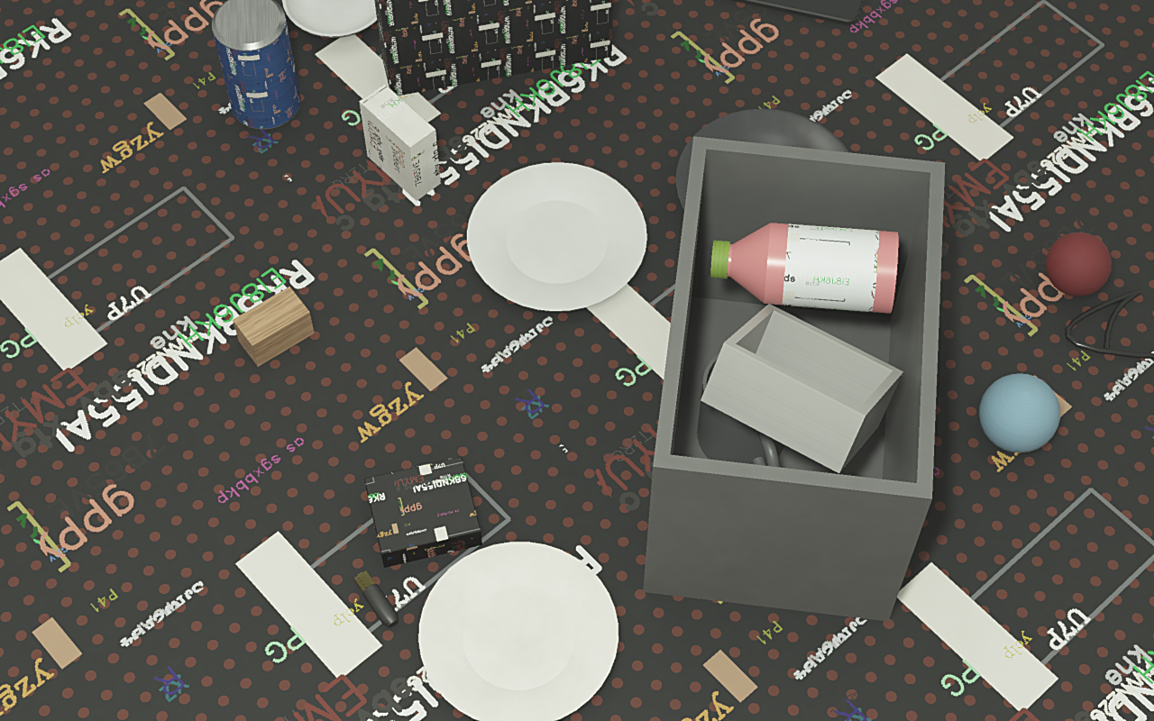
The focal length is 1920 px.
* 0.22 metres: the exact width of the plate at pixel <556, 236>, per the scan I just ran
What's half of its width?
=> That comes to 0.11 metres.
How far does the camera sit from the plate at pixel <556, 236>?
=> Seen from the camera, the plate at pixel <556, 236> lies at a depth of 2.37 metres.
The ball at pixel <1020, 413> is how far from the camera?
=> The scene depth at the ball at pixel <1020, 413> is 2.16 metres.
